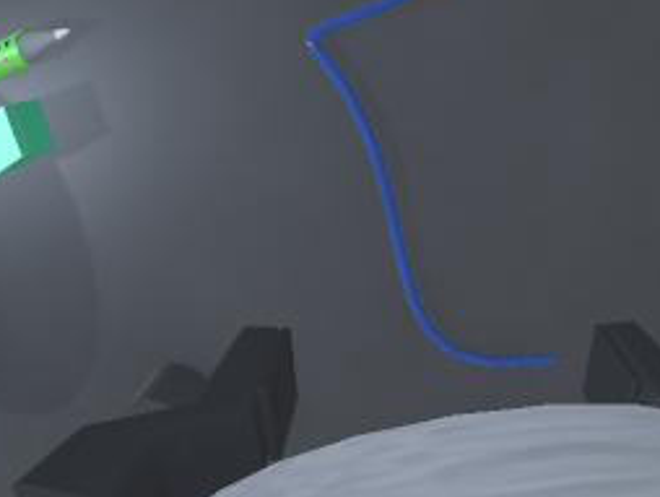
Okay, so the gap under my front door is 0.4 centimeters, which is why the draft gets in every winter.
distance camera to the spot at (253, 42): 17.9 centimeters
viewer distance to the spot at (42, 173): 21.2 centimeters
